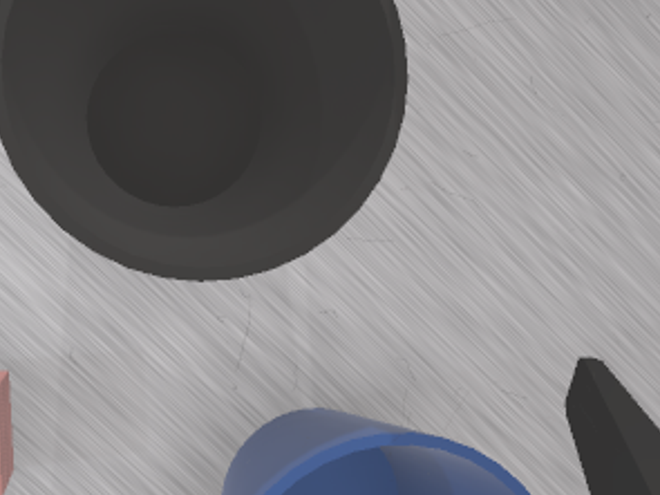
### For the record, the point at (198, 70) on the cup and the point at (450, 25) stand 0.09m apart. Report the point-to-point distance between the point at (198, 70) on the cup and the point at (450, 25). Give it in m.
0.09m

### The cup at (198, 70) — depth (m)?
~0.27m

